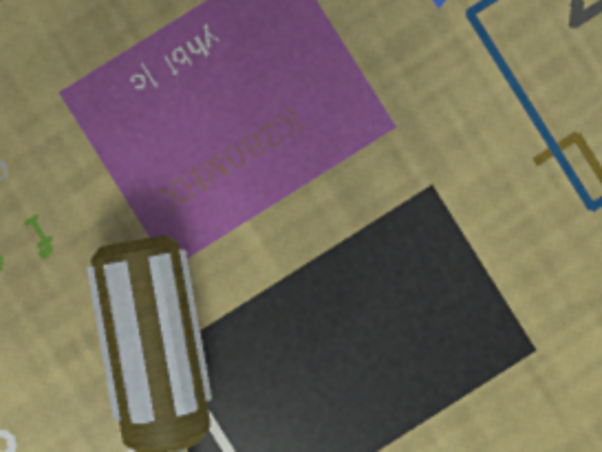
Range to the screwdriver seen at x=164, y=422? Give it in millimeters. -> 179mm
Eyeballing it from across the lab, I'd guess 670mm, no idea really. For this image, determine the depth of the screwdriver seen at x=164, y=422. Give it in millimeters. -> 179mm
